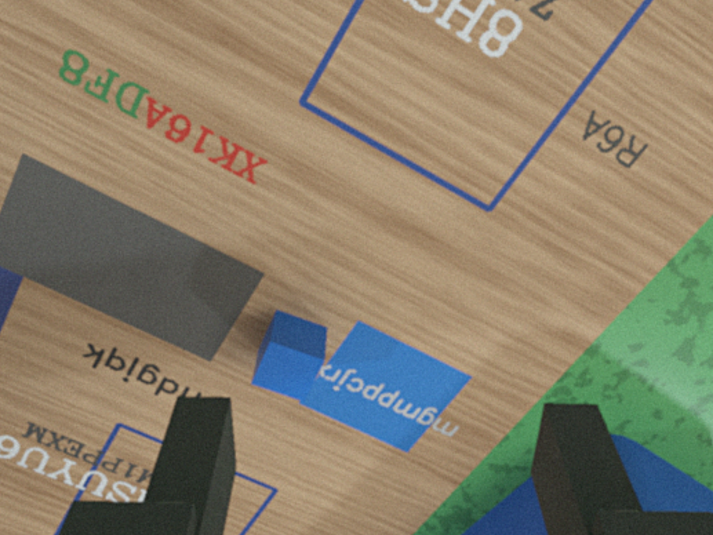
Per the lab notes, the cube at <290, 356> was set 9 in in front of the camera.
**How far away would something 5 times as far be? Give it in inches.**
45 in

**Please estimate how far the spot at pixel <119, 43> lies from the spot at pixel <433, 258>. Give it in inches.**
4 in

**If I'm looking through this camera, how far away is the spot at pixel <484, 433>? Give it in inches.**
11 in

